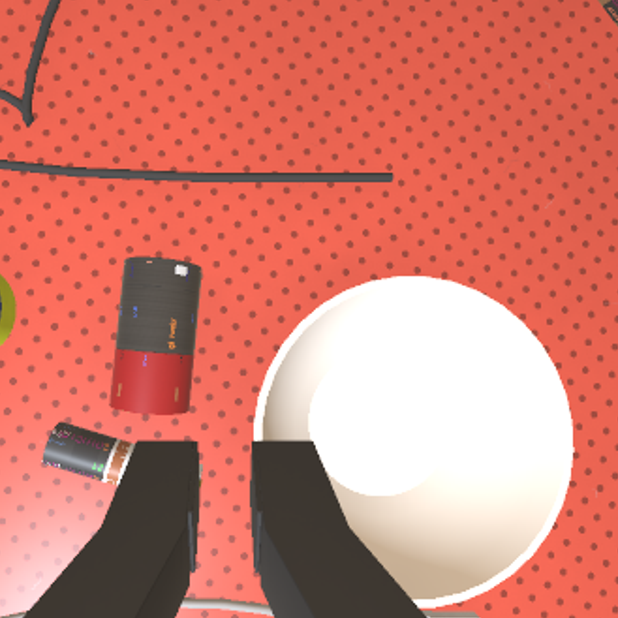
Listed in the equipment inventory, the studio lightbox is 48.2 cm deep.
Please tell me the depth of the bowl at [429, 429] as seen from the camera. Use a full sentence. The bowl at [429, 429] has a depth from the camera of 21.8 cm.
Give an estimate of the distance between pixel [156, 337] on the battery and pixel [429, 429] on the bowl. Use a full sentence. The segment joining pixel [156, 337] on the battery and pixel [429, 429] on the bowl has a length of 13.2 cm.
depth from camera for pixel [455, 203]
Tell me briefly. The distance from the camera to pixel [455, 203] is 23.5 cm.
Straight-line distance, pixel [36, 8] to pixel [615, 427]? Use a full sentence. In the real scene, pixel [36, 8] and pixel [615, 427] are separated by 34 cm, point to point.
